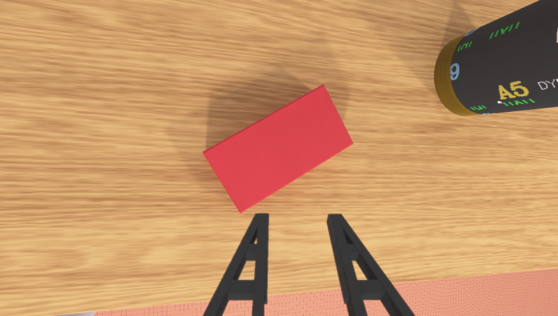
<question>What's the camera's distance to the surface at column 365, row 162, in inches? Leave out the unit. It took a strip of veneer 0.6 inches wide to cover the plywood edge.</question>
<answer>7.5</answer>
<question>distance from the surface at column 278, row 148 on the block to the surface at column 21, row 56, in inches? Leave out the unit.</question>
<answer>6.2</answer>
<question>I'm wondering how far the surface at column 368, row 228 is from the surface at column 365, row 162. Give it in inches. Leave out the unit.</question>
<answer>2.1</answer>
